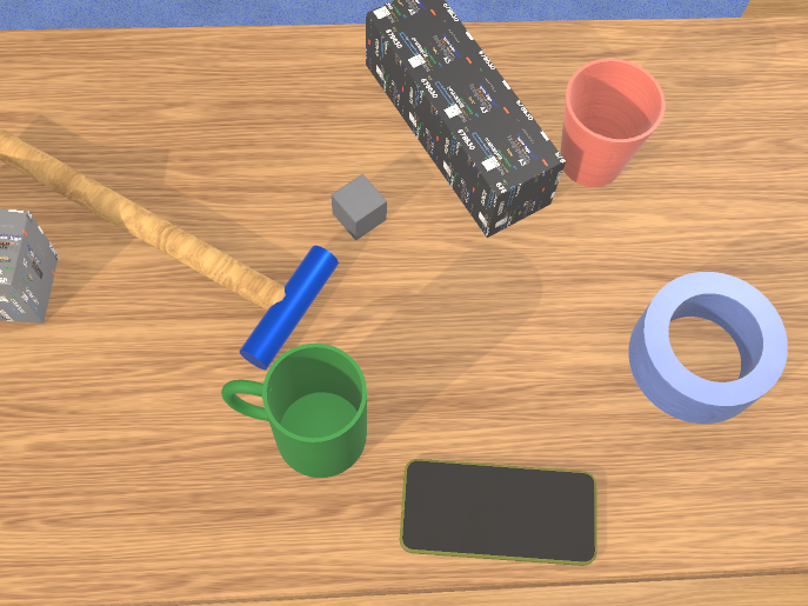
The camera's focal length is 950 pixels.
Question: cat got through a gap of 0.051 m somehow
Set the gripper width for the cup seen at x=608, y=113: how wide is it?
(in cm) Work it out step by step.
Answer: Depth: about 80.9 cm
Endpoints: (565, 162), (641, 67)
Size in pixels = sqrt((641 - 565)^2 + (162 - 67)^2) = 122 px
Physical size = depth * size in pixels / focal length = 80.9 * 122 / 950 = 10.4 cm
